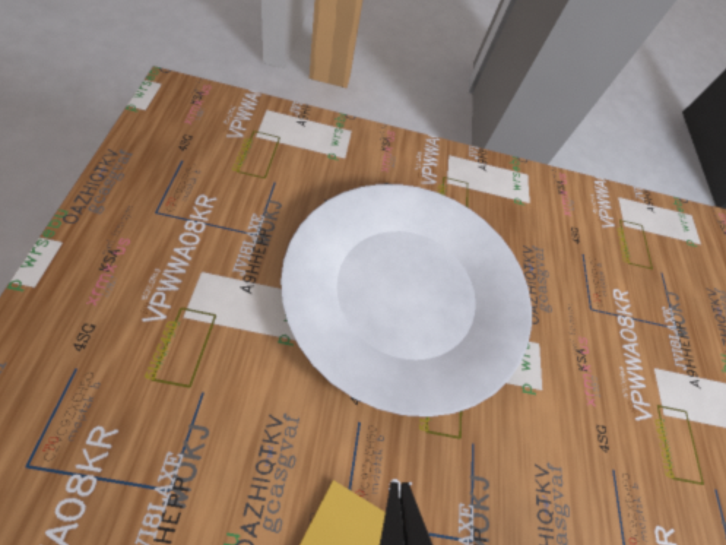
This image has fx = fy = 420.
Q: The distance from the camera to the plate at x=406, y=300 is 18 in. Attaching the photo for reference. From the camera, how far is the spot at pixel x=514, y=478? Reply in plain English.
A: The depth is 15.4 in.
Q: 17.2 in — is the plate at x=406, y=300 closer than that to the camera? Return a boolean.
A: false
